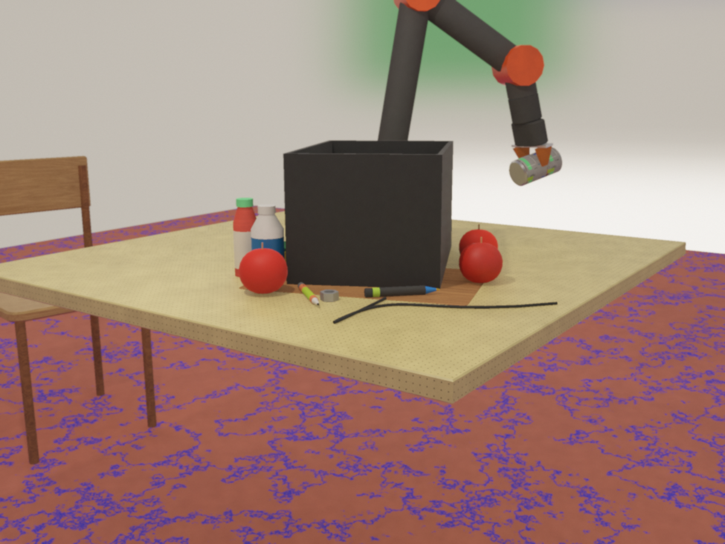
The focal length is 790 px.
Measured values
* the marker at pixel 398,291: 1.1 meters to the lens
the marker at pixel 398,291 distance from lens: 1.1 meters
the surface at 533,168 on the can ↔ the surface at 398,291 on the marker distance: 0.69 meters
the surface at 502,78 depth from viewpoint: 1.64 meters
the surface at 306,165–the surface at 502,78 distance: 0.68 meters
